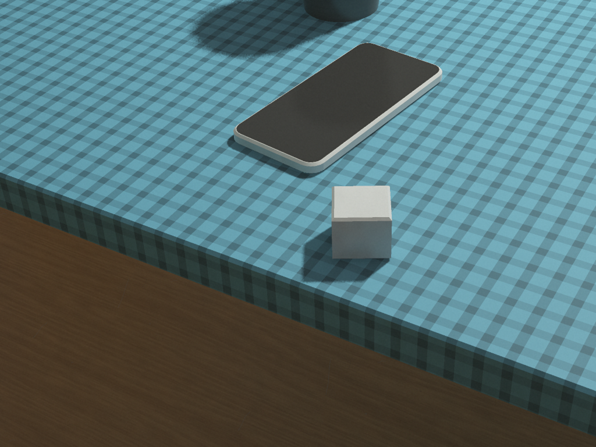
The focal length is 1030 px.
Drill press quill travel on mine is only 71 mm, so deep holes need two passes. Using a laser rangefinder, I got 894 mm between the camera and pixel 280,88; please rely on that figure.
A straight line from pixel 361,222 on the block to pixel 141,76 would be 323 mm long.
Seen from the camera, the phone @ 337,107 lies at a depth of 847 mm.
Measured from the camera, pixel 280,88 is 894 mm away.
